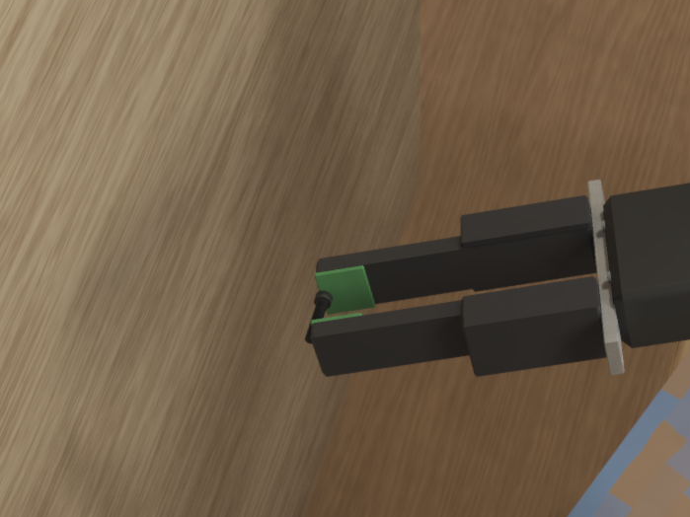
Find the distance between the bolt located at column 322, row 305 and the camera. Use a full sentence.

The depth of the bolt located at column 322, row 305 is 80.6 centimeters.

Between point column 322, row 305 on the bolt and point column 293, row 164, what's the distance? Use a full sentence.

As the crow flies, point column 322, row 305 on the bolt to point column 293, row 164 is 52.8 centimeters.

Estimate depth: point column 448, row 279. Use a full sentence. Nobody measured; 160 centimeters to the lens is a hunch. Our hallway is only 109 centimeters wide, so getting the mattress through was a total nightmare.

Along the camera's viewing axis, point column 448, row 279 is 80.8 centimeters out.

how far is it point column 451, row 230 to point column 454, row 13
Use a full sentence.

A straight line from point column 451, row 230 to point column 454, row 13 would be 28 centimeters long.

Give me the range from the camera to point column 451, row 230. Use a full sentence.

Point column 451, row 230 has a depth from the camera of 190.4 centimeters.

